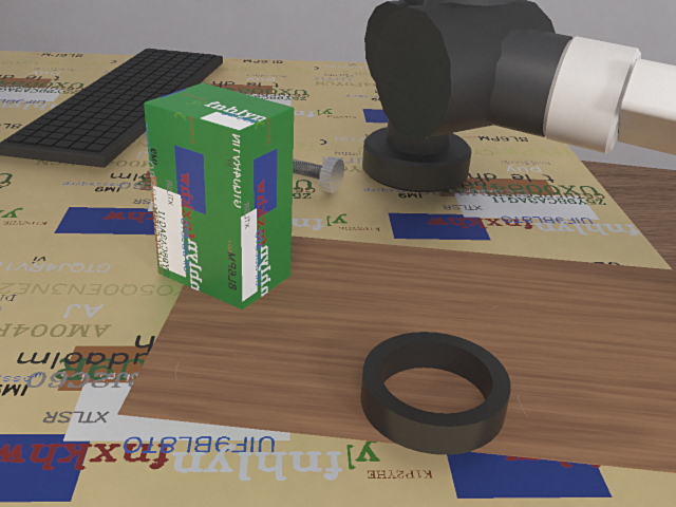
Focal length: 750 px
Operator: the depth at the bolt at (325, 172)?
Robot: I'd say 0.787 metres.
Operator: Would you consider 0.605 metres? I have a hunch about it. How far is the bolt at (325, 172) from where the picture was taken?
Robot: The depth is 0.787 metres.
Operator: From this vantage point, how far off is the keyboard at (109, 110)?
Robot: I'd say 0.951 metres.
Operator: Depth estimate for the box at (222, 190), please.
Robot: That's 0.566 metres.
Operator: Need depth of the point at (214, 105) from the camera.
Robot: It's 0.576 metres away.
